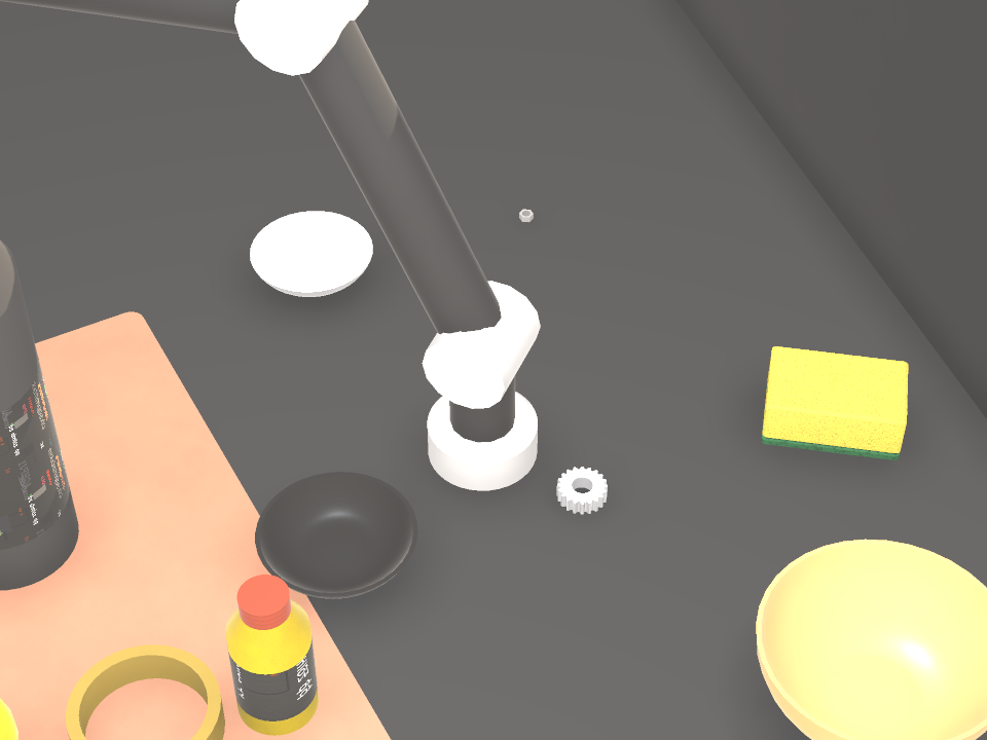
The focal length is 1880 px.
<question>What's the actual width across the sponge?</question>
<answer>0.094 m</answer>
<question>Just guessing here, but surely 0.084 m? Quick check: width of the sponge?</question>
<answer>0.094 m</answer>
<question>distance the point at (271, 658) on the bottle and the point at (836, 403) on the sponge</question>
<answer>0.433 m</answer>
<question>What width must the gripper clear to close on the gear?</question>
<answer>0.034 m</answer>
